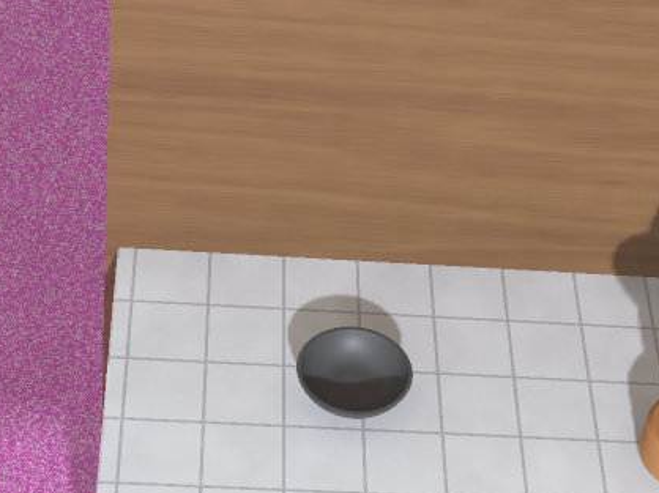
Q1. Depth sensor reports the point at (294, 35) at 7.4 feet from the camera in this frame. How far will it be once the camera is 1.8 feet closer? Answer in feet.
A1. 5.6 feet

